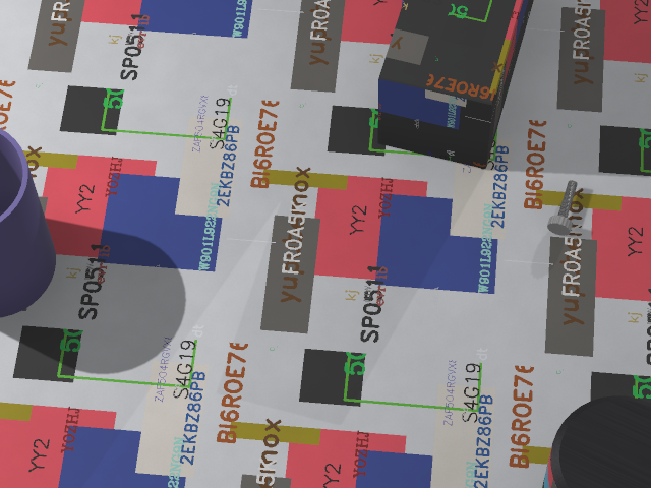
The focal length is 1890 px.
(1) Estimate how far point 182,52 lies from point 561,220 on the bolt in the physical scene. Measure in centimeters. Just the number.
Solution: 27
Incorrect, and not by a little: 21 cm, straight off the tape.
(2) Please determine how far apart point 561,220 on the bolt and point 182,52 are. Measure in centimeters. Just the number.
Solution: 21
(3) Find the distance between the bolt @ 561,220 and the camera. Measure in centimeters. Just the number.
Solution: 88
